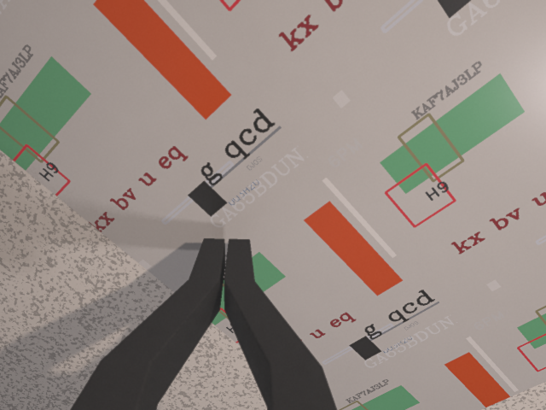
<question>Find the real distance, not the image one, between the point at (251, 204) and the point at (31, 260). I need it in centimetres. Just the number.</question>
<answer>11.1</answer>
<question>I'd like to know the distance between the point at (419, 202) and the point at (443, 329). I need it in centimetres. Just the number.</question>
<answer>7.4</answer>
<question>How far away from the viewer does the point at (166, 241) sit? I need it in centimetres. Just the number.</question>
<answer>17.6</answer>
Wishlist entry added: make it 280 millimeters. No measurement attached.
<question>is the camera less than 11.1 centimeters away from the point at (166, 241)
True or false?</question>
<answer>False.</answer>
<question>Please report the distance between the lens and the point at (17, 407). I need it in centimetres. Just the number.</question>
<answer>23</answer>
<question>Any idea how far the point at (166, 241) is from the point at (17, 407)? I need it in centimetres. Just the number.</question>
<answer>16.3</answer>
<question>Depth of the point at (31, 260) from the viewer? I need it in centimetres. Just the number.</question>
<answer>18</answer>
